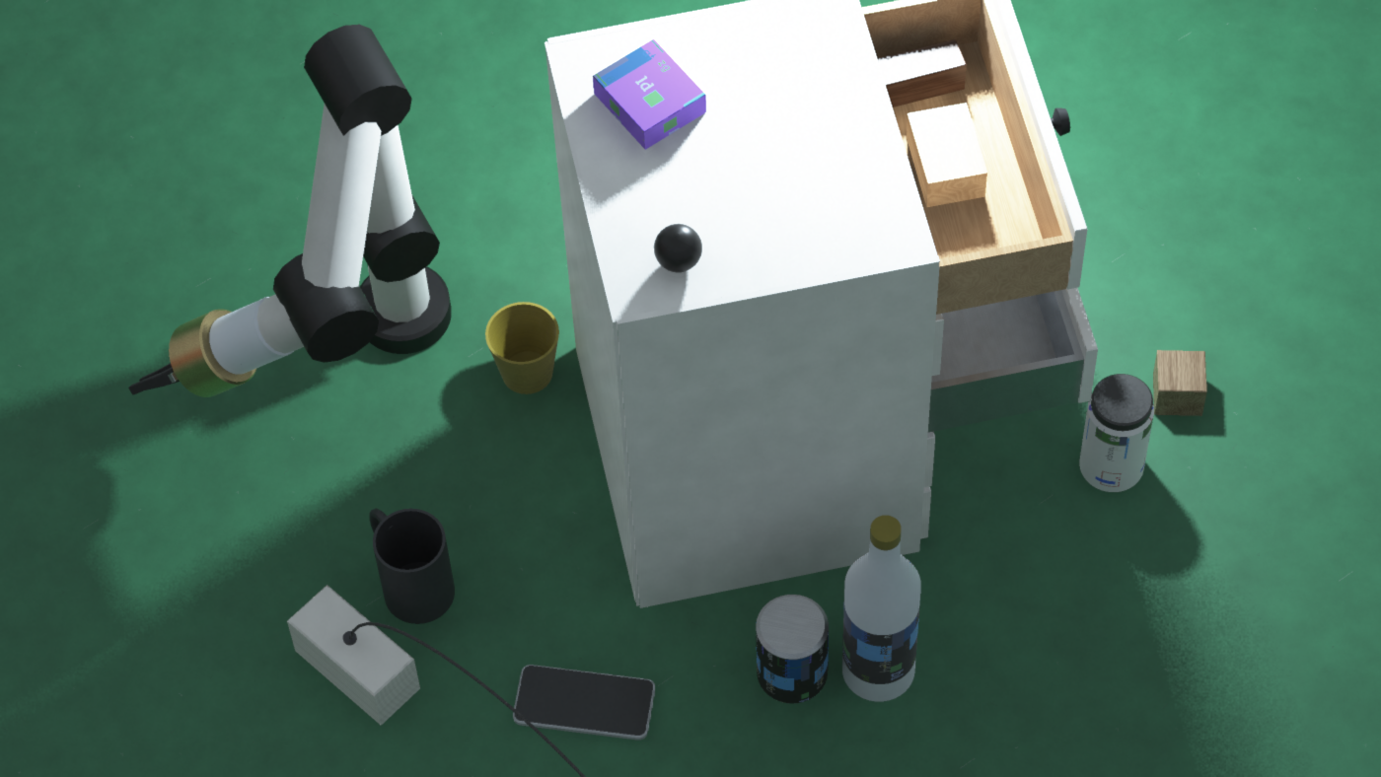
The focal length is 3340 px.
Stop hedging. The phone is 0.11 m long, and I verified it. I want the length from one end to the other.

0.11 m

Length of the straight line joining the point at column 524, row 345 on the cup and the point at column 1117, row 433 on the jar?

About 0.52 m

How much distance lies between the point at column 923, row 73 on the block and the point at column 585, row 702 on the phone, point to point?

About 0.58 m

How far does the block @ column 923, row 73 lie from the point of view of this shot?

About 2.55 m

